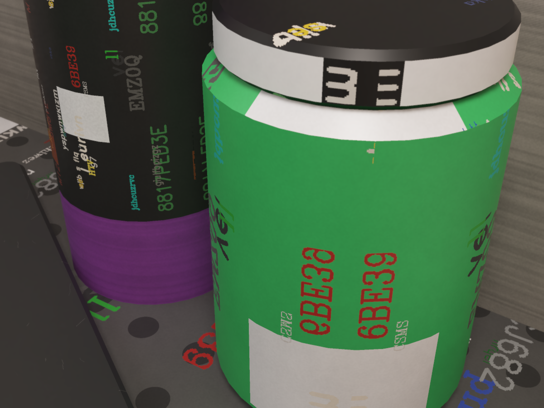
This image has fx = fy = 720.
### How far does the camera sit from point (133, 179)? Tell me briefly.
Around 25.3 centimeters.

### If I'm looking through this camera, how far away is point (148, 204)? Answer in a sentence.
It's 25.9 centimeters away.

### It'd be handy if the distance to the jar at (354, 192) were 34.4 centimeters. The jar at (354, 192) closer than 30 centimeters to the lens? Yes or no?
Yes.

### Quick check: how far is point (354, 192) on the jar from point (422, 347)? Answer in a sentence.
The distance is about 6.1 centimeters.

